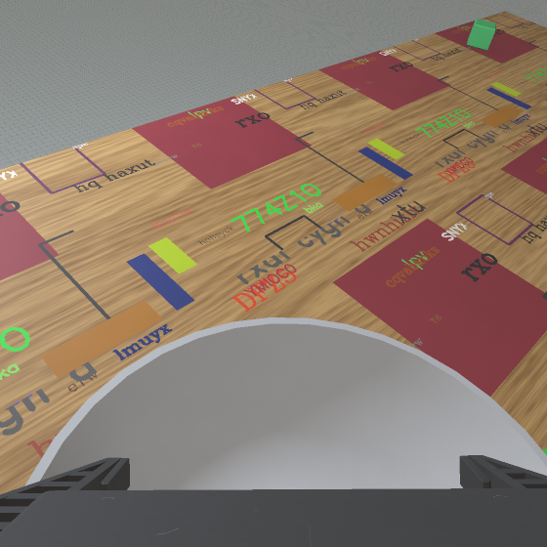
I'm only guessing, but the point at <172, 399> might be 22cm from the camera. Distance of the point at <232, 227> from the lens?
Approximately 30.4cm.
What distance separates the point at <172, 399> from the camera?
Approximately 18.9cm.
